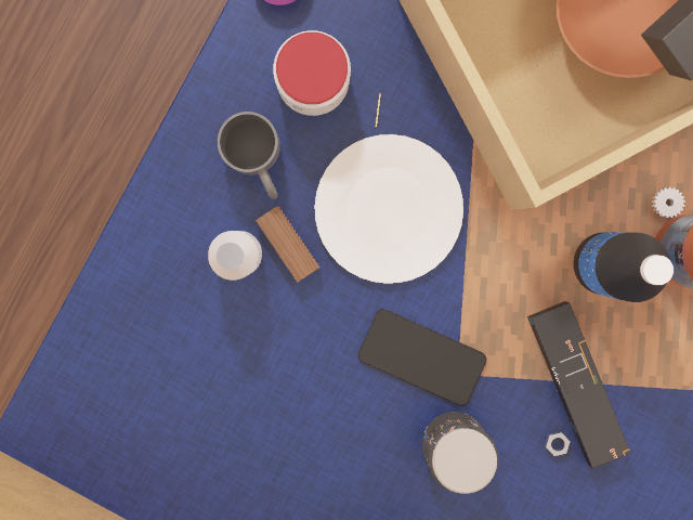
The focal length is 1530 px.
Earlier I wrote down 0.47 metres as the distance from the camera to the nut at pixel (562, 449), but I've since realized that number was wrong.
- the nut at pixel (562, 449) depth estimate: 1.85 metres.
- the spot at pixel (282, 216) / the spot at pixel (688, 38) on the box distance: 0.51 metres.
